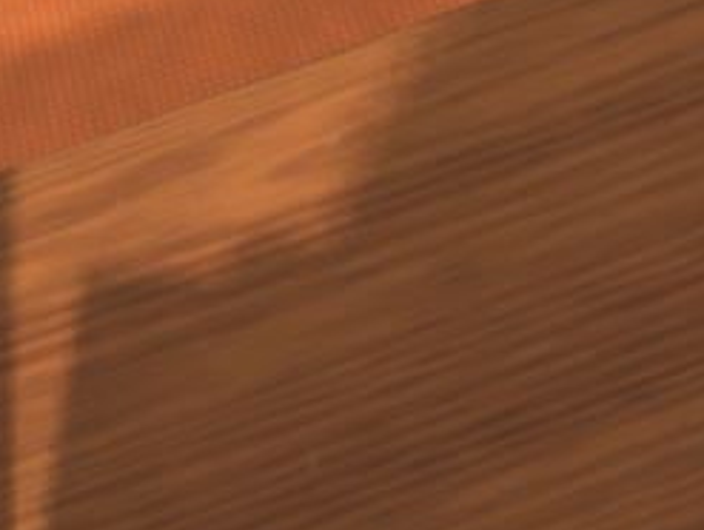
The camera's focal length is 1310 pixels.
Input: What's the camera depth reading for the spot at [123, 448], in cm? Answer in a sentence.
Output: The depth is 19.9 cm.
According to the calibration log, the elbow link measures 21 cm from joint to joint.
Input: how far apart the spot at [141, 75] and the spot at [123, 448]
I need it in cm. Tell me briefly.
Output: About 105.6 cm, straight-line.
